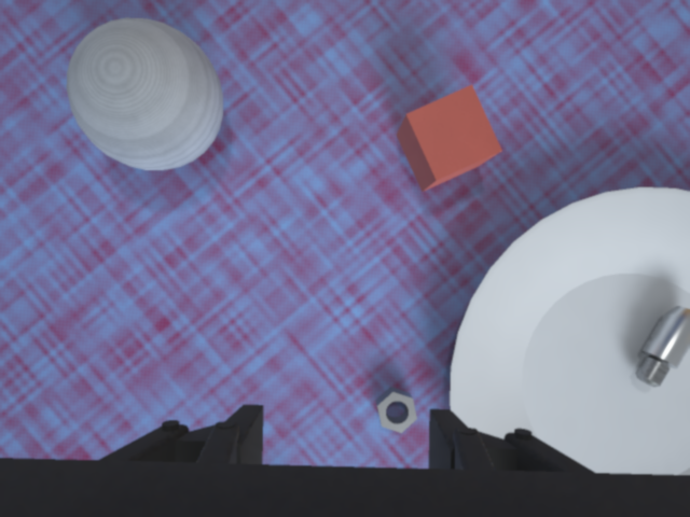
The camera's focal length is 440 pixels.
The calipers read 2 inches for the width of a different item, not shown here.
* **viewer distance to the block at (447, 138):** 8 inches.
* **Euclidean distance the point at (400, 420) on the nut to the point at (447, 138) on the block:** 6 inches.
